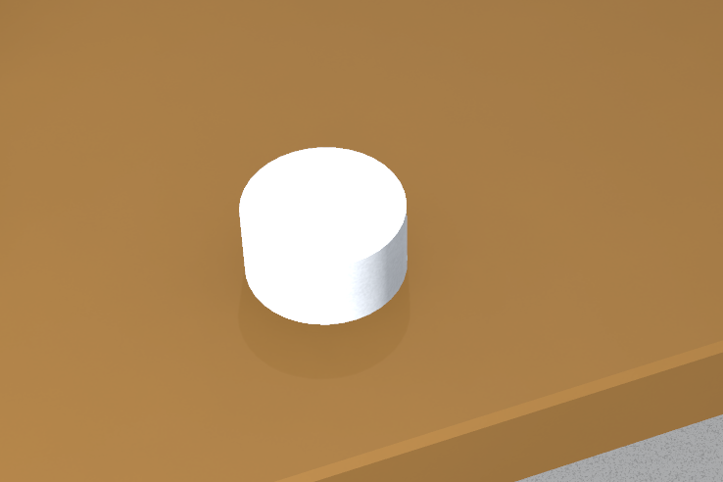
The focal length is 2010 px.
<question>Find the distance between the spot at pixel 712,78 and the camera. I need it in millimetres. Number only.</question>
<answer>558</answer>
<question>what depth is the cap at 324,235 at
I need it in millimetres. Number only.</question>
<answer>492</answer>
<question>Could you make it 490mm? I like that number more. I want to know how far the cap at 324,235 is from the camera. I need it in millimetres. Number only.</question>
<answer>492</answer>
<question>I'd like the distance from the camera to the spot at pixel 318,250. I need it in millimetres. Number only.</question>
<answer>489</answer>
